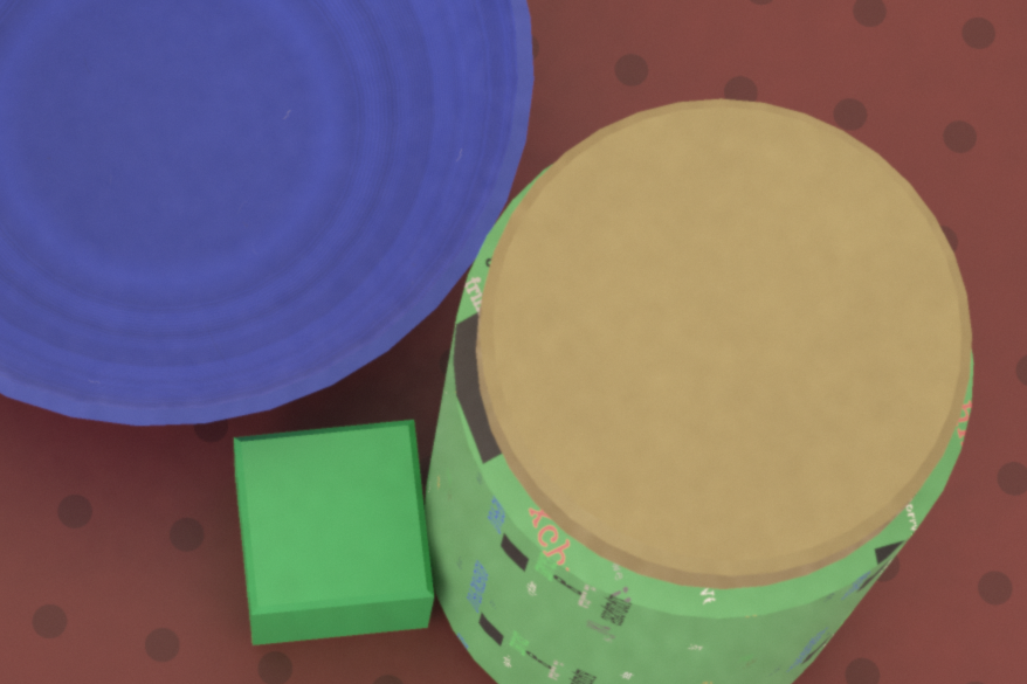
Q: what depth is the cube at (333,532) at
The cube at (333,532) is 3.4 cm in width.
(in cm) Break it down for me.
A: Physical size = 3.4 cm (as stated)
Edges: (243, 541), (424, 522)
Size in pixels = √((424 - 243)² + (541 - 522)²) = 182 px
Focal length ≈ 3900 px
Distance from the camera = focal length × physical size / size in pixels = 3900 × 3.4 / 182 = 72.9 cm
